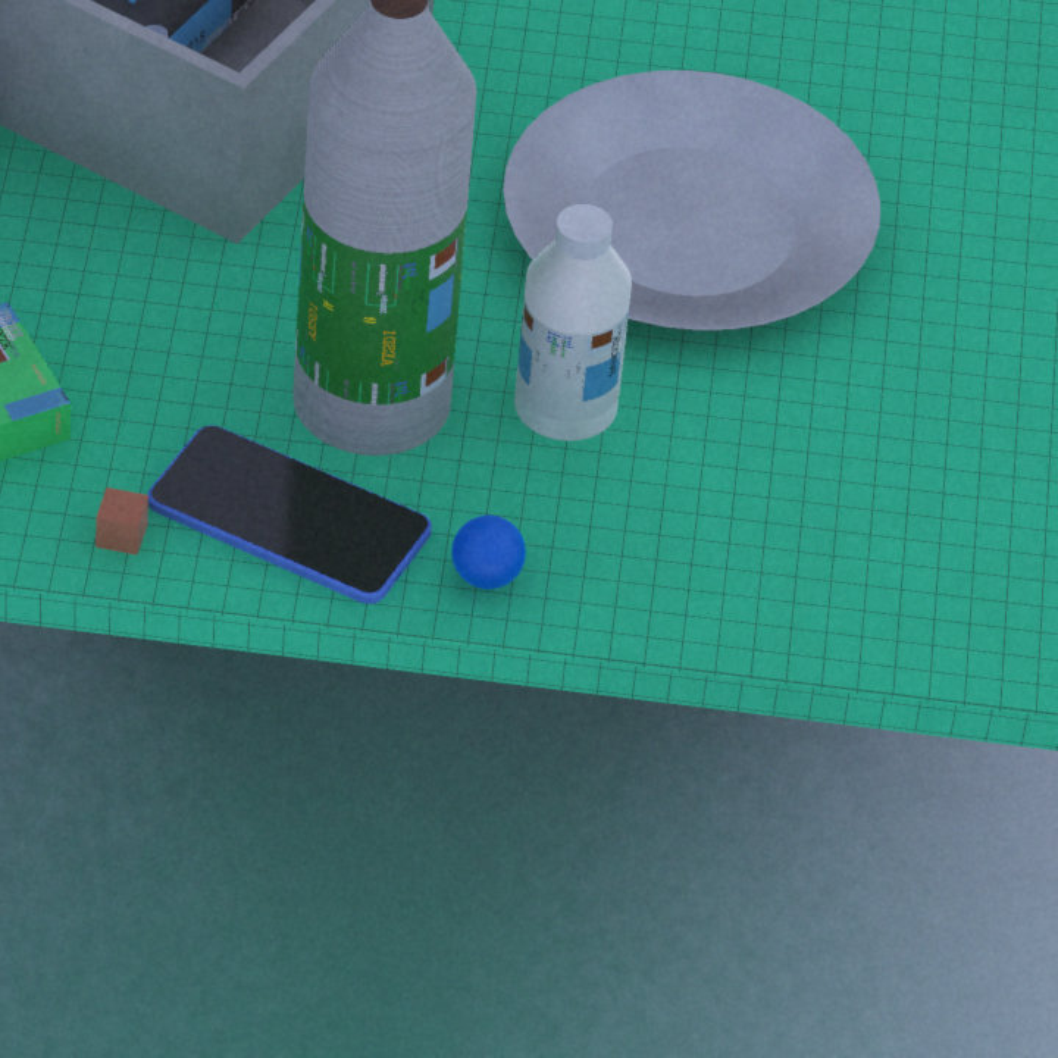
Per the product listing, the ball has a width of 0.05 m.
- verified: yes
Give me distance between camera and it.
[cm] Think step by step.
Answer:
Physical size ≈ 5.0 cm (from the question)
Endpoints: (451, 552), (525, 552)
Size in pixels = 525 − 451 = 74 px
Focal length ≈ 5640 px
Distance from the camera = focal length × physical size ÷ size in pixels = 5640 × 5.0 ÷ 74 = 381.1 cm
